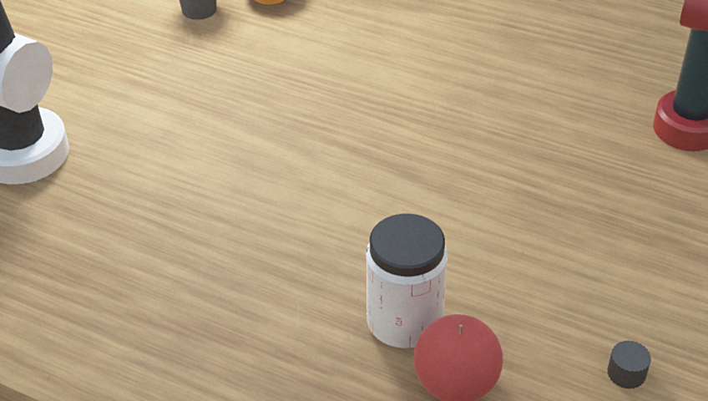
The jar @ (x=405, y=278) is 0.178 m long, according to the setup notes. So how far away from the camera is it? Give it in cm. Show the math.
Real span = 17.8 cm (as stated)
Endpoints: (407, 214), (407, 347)
Span in the image = 347 - 214 = 133 px
Focal length ≈ 1100 px
Distance from the camera = focal length * real span / span in the image = 1100 * 17.8 / 133 = 147.2 cm
